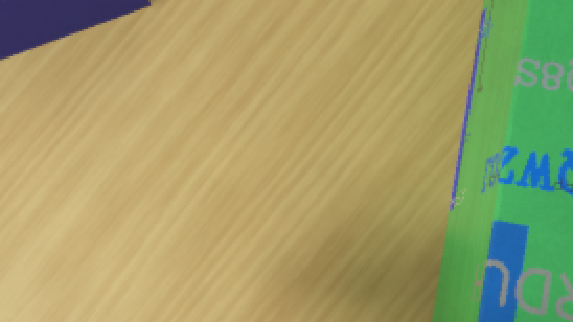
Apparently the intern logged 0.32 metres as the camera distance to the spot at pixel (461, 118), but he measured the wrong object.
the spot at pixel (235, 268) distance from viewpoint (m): 0.248
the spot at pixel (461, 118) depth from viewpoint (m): 0.259
